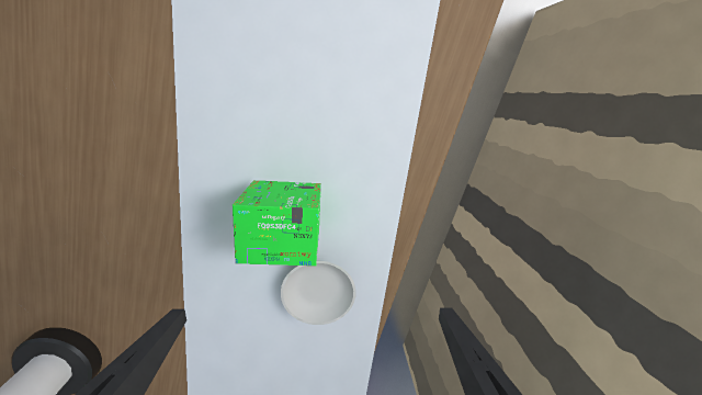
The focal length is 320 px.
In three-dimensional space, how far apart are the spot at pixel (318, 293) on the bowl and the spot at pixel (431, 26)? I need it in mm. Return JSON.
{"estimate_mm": 316}
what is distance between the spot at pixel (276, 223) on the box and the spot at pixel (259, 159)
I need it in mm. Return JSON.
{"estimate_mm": 94}
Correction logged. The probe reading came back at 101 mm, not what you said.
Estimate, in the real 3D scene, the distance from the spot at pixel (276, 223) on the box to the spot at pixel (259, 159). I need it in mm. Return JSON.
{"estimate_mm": 101}
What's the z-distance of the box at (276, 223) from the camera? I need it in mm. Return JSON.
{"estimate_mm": 297}
